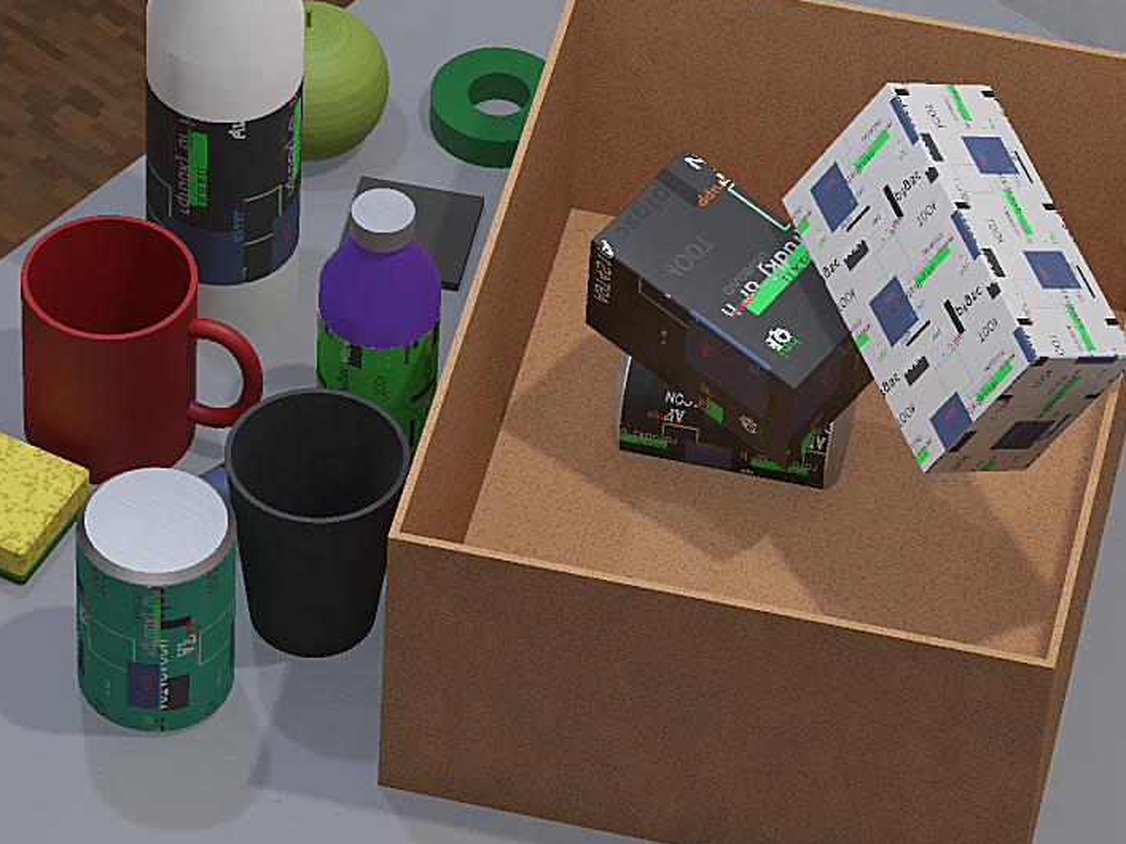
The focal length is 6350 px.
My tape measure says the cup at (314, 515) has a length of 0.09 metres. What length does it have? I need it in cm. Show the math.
Actual size ≈ 9.0 cm, as given
Answer: 9.0 cm
